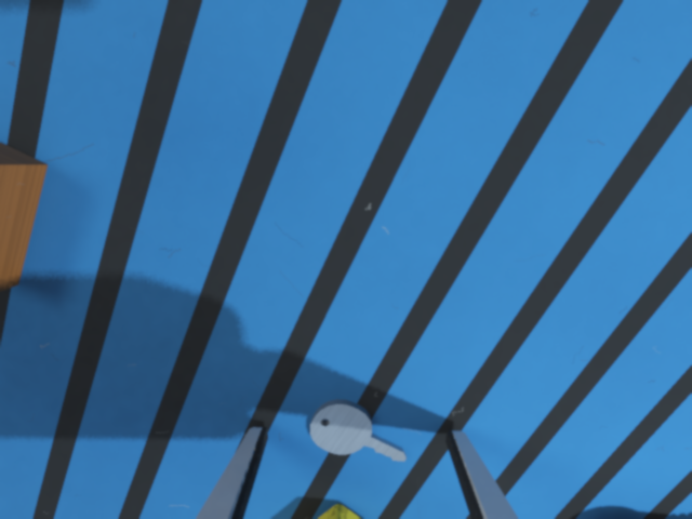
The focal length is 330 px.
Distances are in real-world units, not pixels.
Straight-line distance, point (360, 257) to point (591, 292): 9.1 centimetres.
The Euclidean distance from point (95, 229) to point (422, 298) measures 12.6 centimetres.
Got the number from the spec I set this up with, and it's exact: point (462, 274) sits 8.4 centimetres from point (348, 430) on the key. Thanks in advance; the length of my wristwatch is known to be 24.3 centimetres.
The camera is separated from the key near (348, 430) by 14.3 centimetres.
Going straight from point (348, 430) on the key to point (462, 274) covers 8.4 centimetres.
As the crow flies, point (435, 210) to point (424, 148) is 2.2 centimetres.
